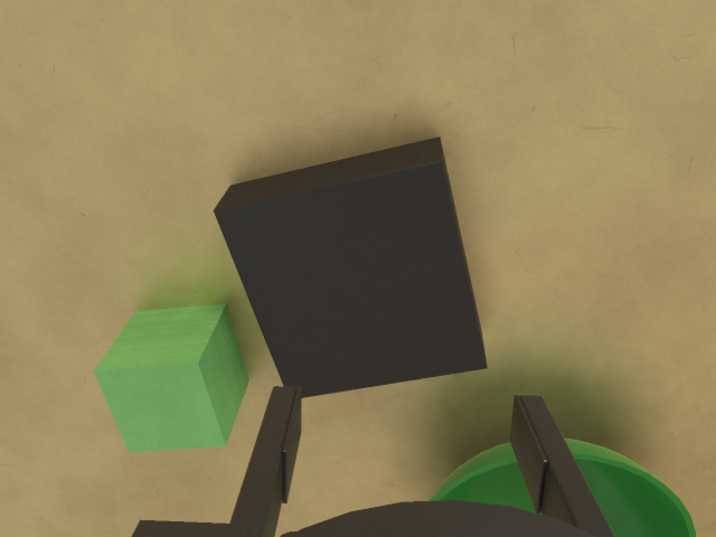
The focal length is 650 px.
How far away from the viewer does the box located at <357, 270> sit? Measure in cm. Relative to the camera, the box located at <357, 270> sits at a depth of 26.8 centimeters.
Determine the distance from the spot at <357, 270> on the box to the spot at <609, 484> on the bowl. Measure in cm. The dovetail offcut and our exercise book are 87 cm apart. The segment joining the spot at <357, 270> on the box and the spot at <609, 484> on the bowl has a length of 19.2 centimeters.
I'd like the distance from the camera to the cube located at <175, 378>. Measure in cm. Measured from the camera, the cube located at <175, 378> is 28 centimeters away.
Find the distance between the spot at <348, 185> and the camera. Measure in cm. Measured from the camera, the spot at <348, 185> is 25 centimeters away.
